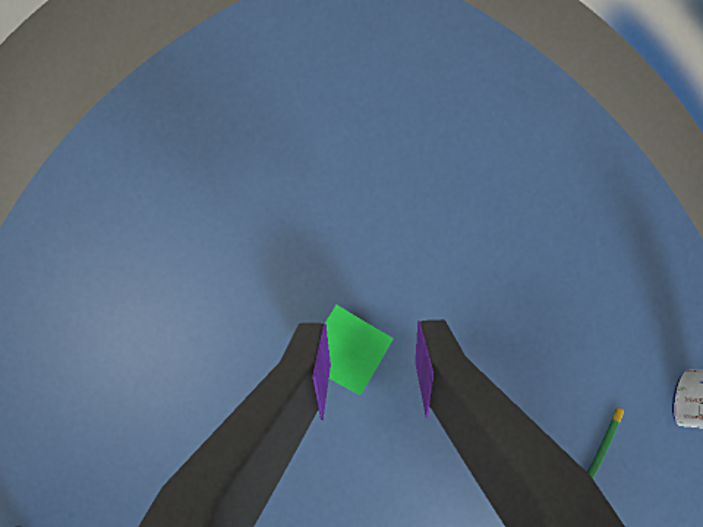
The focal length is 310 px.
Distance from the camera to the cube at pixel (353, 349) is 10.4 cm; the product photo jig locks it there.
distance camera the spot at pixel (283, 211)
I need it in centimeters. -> 13.7
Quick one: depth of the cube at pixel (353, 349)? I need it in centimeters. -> 10.4
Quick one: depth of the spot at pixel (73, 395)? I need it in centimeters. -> 10.4
